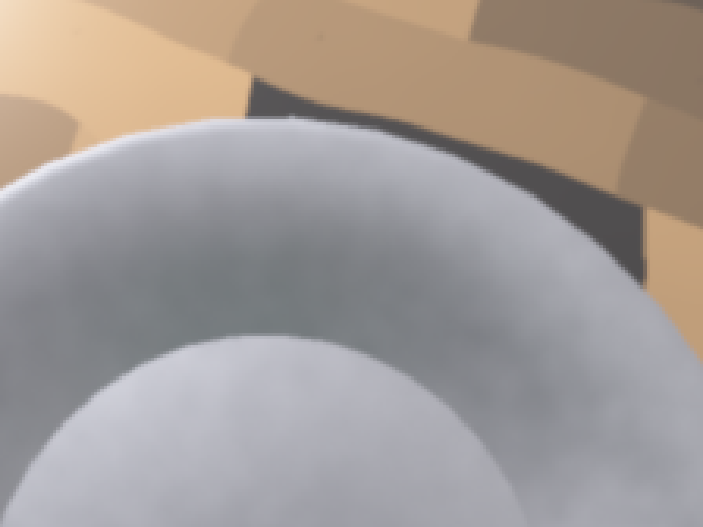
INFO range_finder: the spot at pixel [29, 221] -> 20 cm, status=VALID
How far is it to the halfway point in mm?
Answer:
100mm
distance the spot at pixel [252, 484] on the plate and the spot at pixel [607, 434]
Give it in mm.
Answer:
72mm
